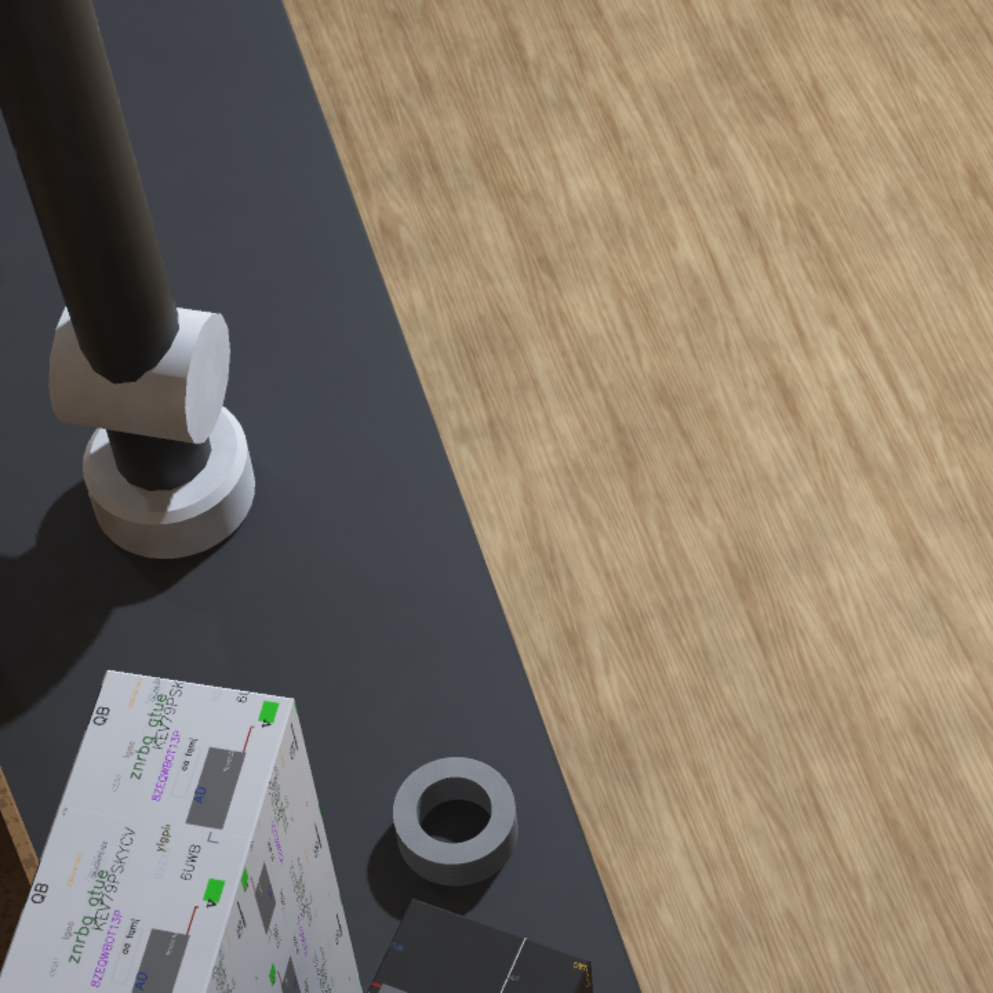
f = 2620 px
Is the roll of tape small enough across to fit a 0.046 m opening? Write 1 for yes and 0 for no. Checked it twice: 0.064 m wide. 0
